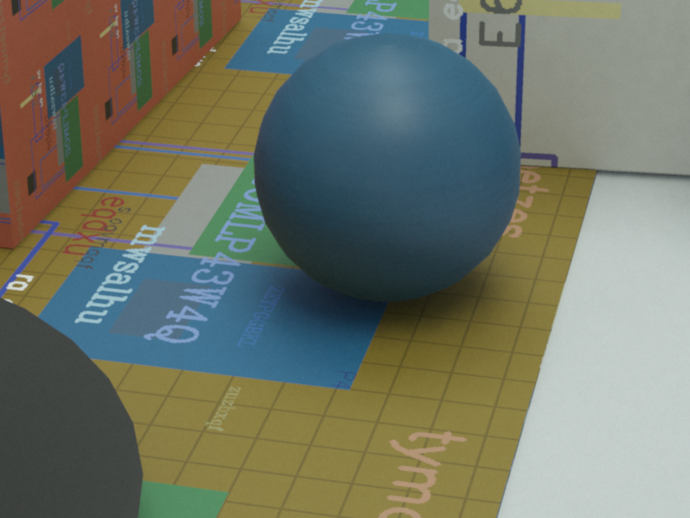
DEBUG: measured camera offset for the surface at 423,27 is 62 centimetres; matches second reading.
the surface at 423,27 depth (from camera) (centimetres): 62
